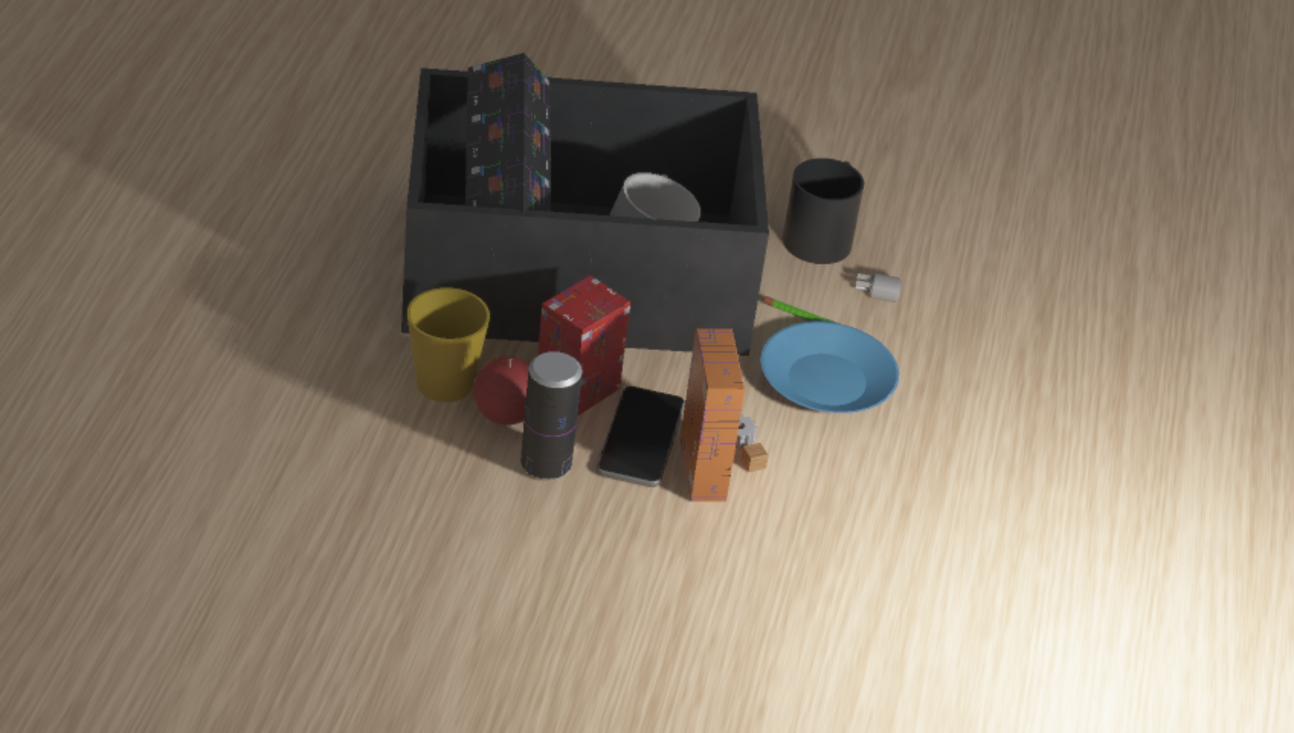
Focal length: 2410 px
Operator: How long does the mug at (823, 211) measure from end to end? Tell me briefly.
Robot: Looks like 0.12 m.
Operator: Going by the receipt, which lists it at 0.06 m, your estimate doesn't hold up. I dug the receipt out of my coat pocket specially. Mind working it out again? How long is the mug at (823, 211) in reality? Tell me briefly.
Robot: 0.06 m.
